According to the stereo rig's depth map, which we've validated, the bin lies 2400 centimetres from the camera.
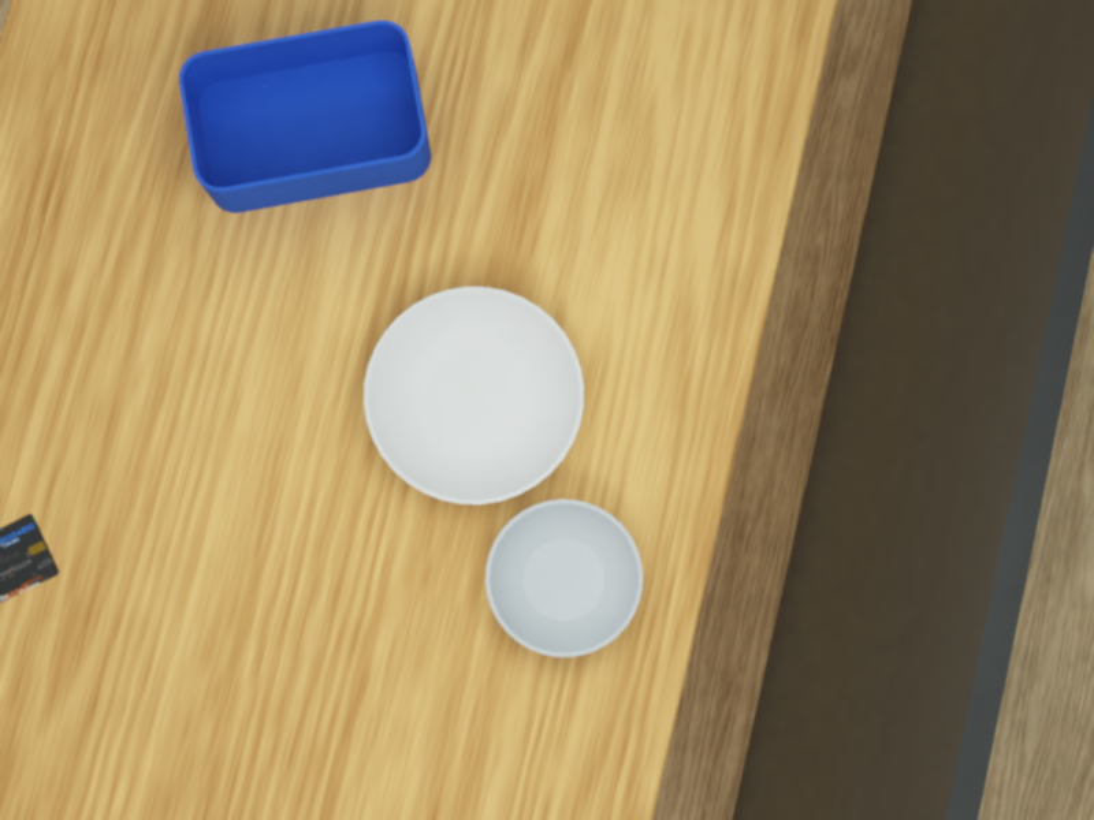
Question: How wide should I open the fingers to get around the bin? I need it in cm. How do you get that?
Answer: 2400 centimetres can't be right, so I'll go by the picture.
Depth: about 142.0 cm
Edges: (289, 35), (318, 197)
Apparent size = sqrt((318 - 289)^2 + (197 - 35)^2) = 165 px
Focal length: about 1800 px
Actual size = depth * apparent size / focal length = 142.0 * 165 / 1800 = 13.0 cm
